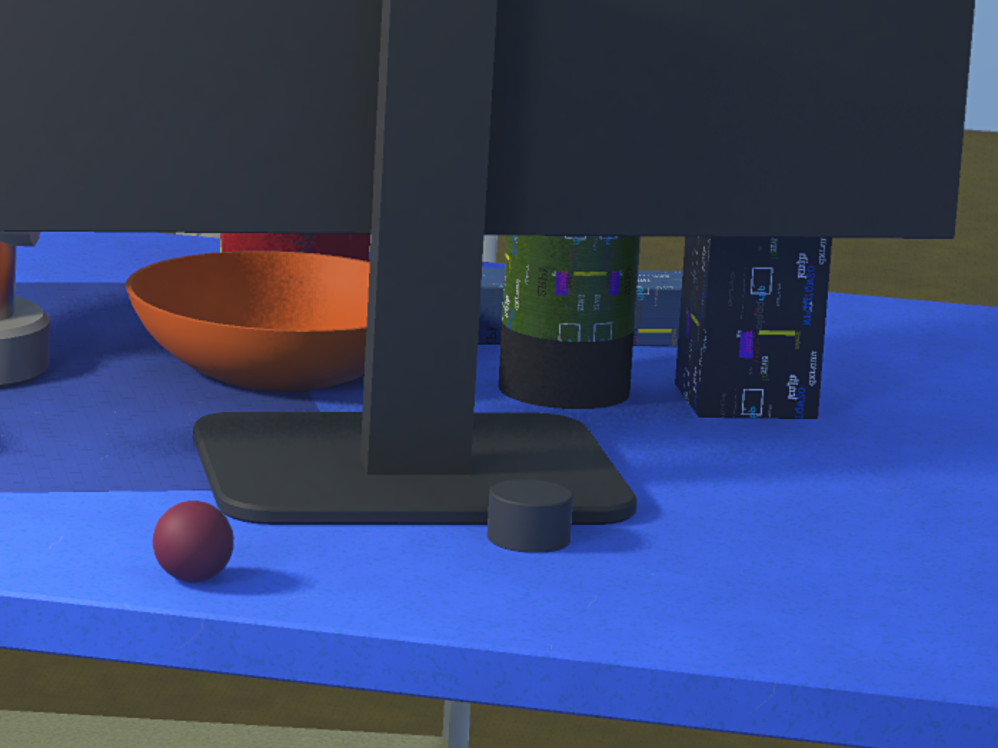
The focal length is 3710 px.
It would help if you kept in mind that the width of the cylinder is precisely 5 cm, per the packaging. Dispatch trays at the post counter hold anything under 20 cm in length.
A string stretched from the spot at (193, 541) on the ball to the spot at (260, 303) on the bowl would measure 56 cm.
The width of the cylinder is 5 cm.
